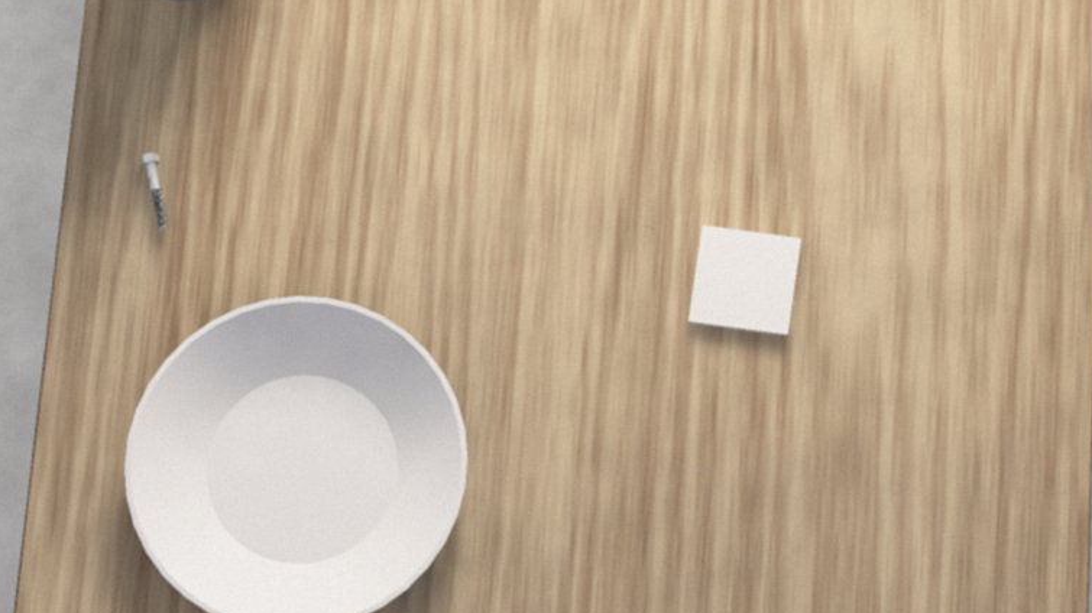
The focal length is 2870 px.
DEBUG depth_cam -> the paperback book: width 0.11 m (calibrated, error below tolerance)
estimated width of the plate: 0.19 m
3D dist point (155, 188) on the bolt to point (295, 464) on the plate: 0.18 m
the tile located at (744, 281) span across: 0.05 m
